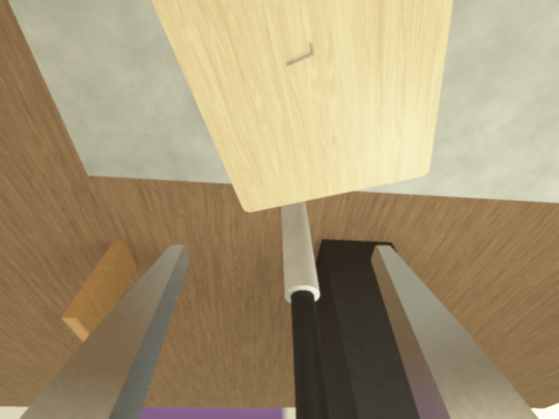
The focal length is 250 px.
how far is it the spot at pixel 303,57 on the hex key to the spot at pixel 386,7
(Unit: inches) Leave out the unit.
4.3
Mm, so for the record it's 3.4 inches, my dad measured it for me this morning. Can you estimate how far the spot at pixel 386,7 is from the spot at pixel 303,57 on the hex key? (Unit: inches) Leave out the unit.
3.4
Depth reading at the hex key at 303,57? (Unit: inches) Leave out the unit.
10.3
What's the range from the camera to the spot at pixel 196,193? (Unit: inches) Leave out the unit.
39.9
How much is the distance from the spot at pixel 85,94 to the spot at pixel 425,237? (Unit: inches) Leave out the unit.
51.4
